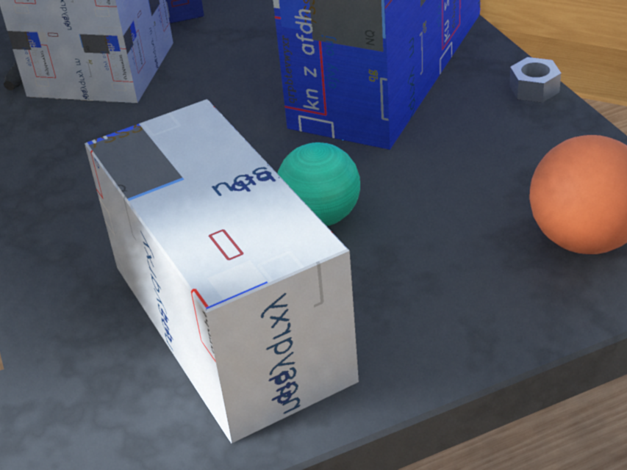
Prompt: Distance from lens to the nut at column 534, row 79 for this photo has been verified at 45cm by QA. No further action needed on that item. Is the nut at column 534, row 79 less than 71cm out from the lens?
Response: Yes

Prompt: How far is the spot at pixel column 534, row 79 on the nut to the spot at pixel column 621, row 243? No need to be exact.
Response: It comes to 11cm.

